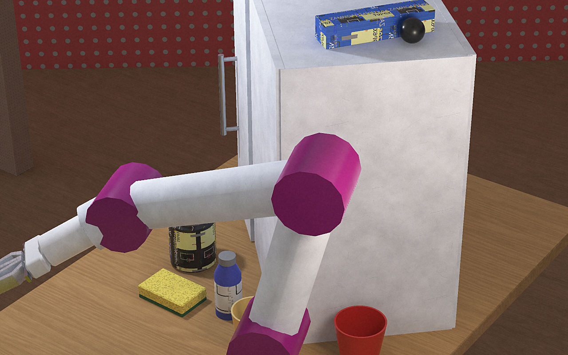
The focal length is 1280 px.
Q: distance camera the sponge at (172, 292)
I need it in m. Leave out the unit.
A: 2.26
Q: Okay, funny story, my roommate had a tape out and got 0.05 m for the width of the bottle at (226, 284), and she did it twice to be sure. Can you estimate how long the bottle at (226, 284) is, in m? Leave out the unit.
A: 0.14
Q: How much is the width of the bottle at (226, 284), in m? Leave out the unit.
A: 0.05
